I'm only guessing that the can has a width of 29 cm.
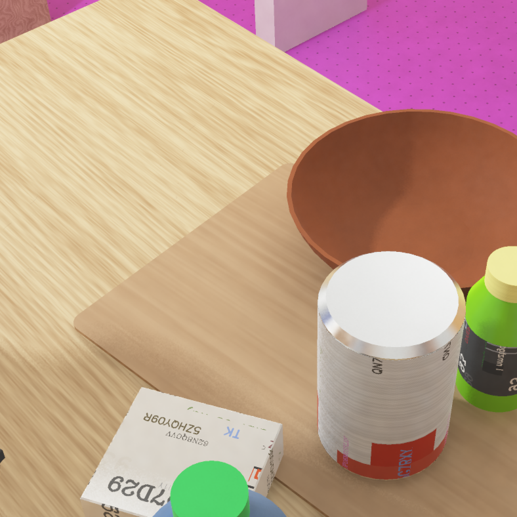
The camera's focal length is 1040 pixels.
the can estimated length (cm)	13
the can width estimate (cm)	7
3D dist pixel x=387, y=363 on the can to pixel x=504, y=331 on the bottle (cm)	9
